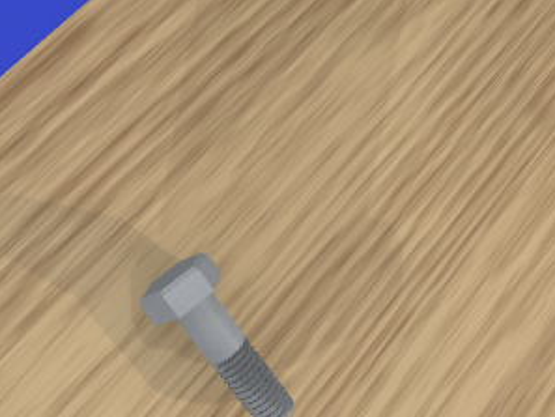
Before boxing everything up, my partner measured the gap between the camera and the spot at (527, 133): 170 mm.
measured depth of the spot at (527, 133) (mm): 170
